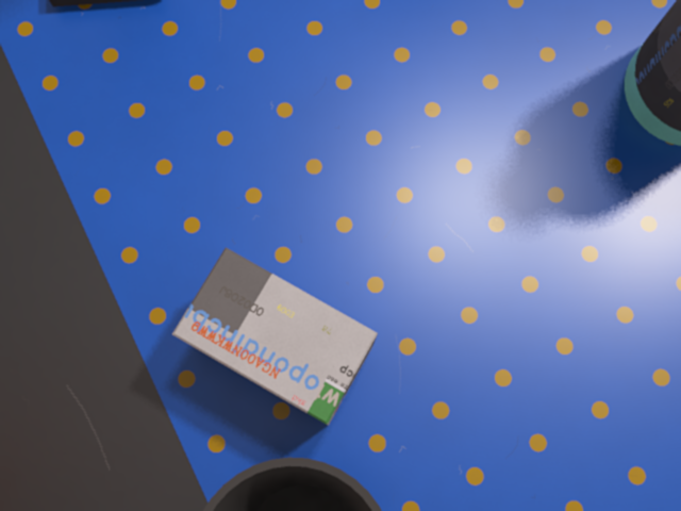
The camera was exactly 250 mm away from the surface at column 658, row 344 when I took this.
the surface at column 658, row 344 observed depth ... 250 mm
